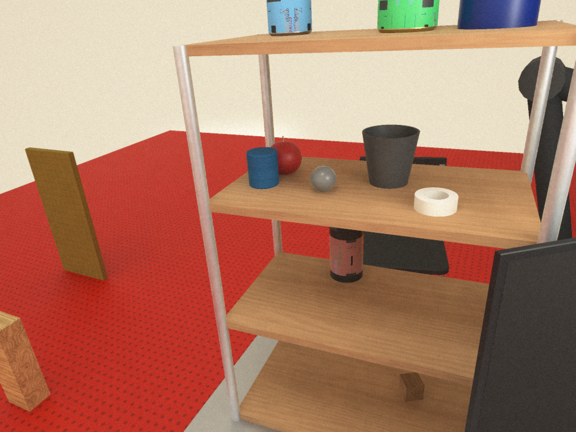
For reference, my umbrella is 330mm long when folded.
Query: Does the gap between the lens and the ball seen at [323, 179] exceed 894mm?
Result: no
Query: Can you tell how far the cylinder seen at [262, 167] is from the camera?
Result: roughly 668mm
